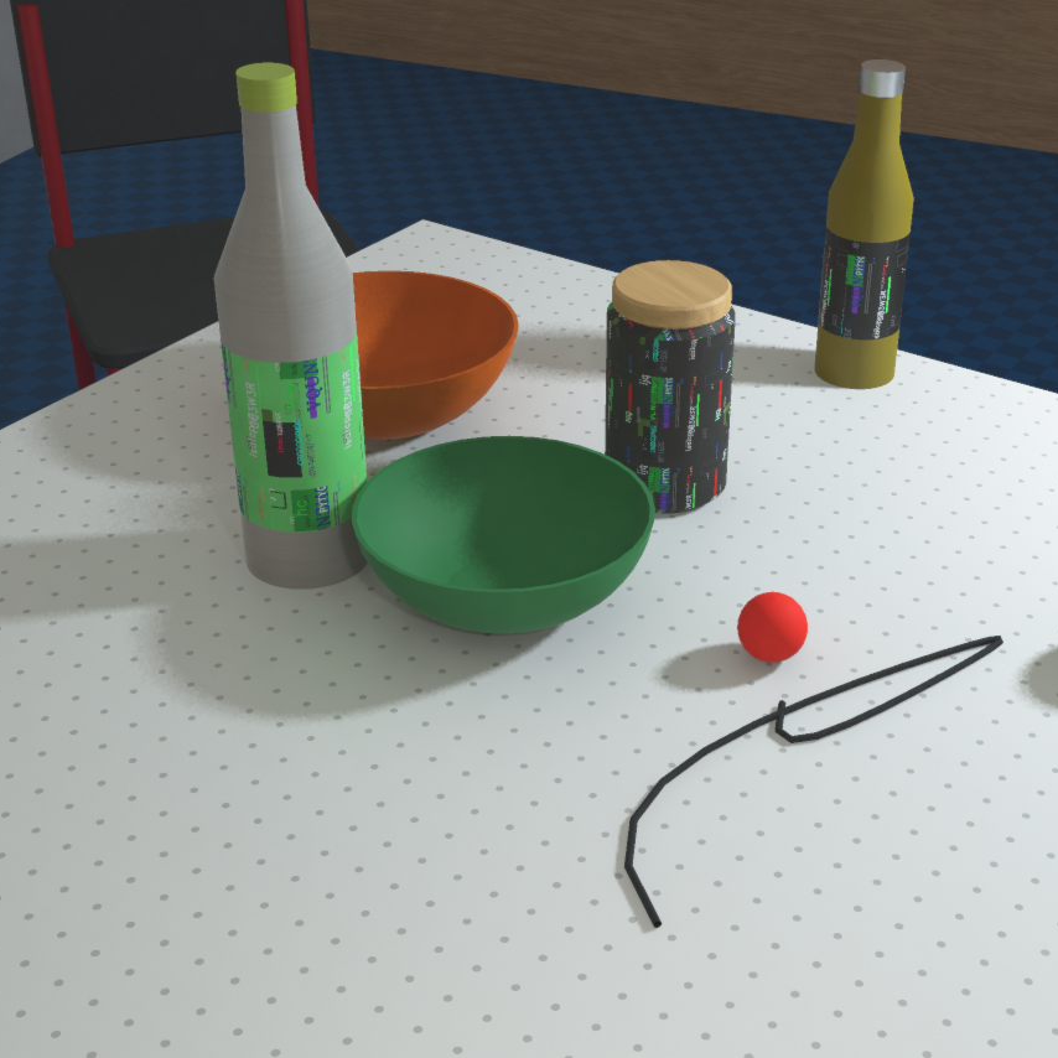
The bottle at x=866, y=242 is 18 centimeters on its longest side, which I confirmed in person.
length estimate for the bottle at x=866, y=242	18 centimeters
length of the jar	12 centimeters
